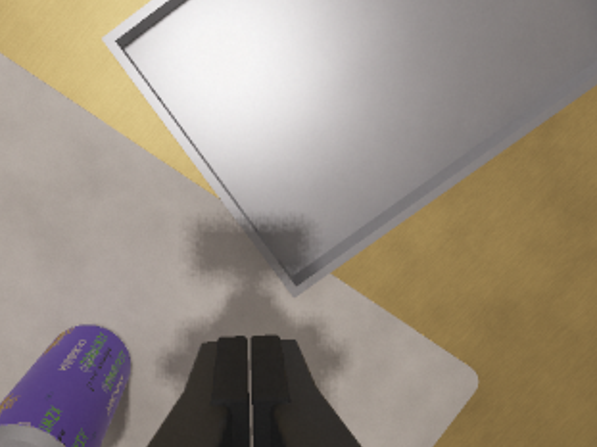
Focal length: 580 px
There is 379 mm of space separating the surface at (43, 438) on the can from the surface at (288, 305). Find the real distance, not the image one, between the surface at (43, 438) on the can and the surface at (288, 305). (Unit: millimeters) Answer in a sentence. Between the surface at (43, 438) on the can and the surface at (288, 305), the distance is 379 mm.
